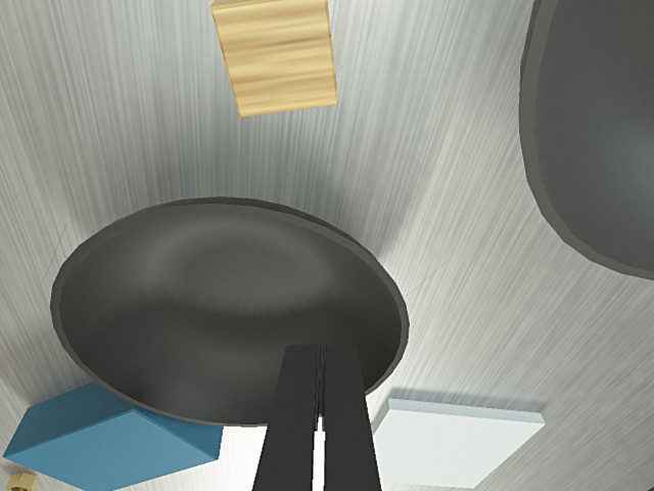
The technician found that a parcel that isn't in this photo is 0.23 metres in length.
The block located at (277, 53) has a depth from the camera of 0.104 metres.
